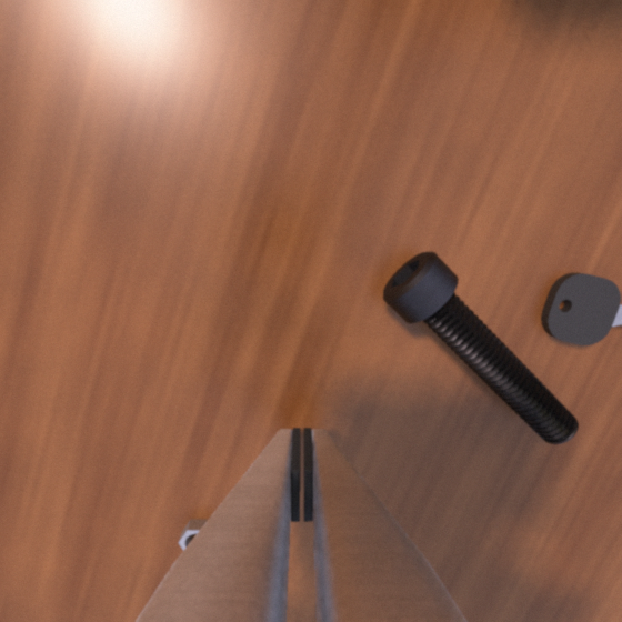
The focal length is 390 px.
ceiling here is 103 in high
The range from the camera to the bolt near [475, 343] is 4 in.
